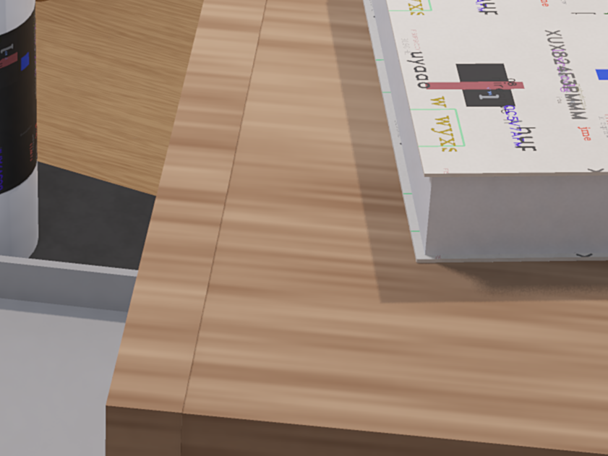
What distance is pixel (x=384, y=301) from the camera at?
About 582 millimeters
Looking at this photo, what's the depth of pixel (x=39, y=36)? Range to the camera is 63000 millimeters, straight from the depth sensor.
I think there's been a mix-up: it looks like 2519 millimeters, not 63000 millimeters.
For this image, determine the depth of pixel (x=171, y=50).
About 2509 millimeters
